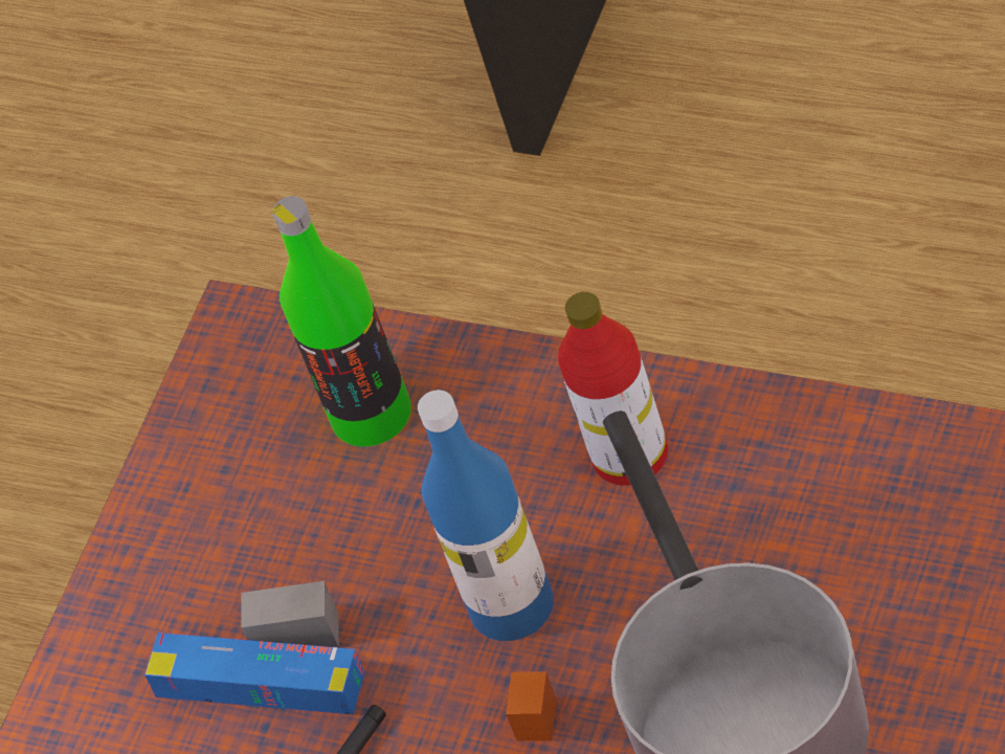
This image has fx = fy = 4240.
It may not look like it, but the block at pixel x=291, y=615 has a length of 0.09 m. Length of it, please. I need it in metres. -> 0.09 meters
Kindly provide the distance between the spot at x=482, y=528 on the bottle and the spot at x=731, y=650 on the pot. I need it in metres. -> 0.27 meters
